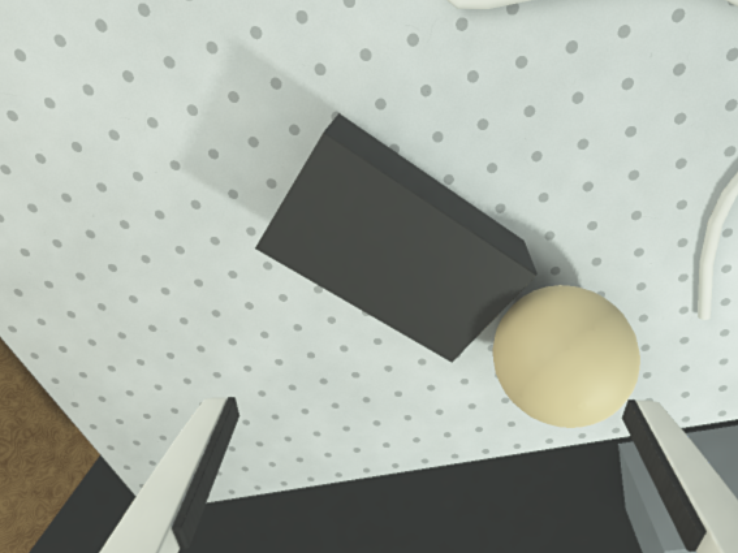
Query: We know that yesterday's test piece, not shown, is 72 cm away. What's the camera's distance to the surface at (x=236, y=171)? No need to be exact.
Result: 26 cm.
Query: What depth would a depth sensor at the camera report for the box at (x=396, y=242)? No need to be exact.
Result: 23 cm.
